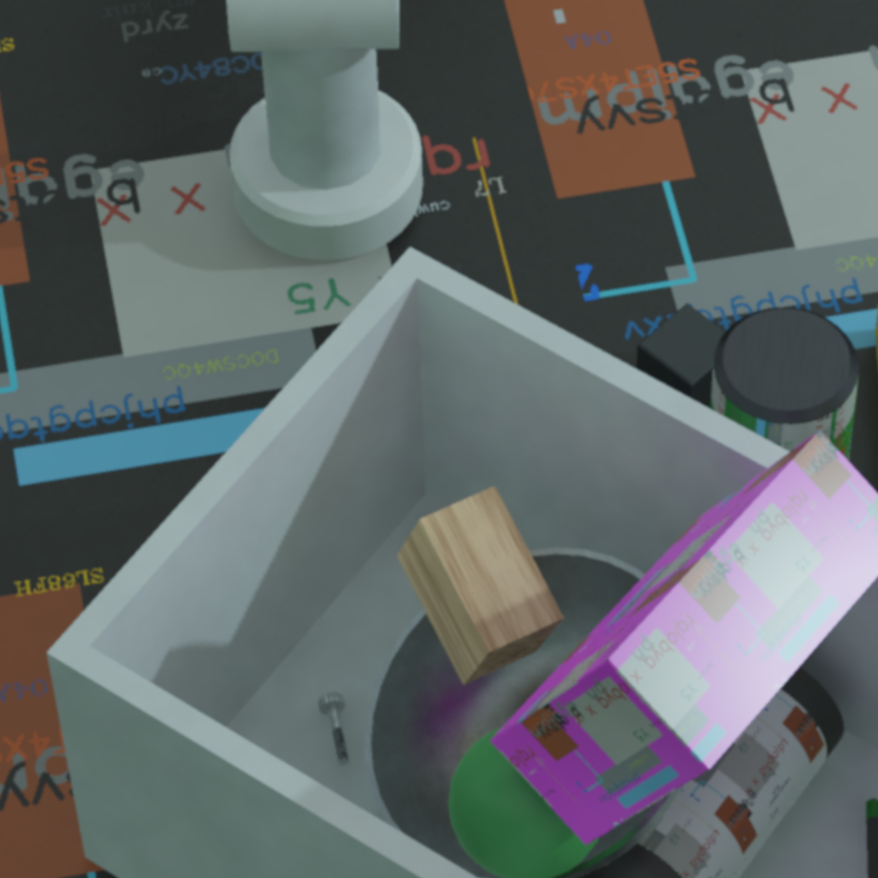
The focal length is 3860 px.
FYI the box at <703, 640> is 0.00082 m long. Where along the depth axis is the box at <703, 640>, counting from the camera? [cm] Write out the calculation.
0.00082 m can't be right, so I'll go by the picture.
Actual size ≈ 18.7 cm
Edges: (551, 805), (860, 476)
Size in the image = √((860 - 551)² + (805 - 476)²) = 451 px
Depth = focal length × actual size / size in the image = 3860 × 18.7 / 451 = 160.0 cm
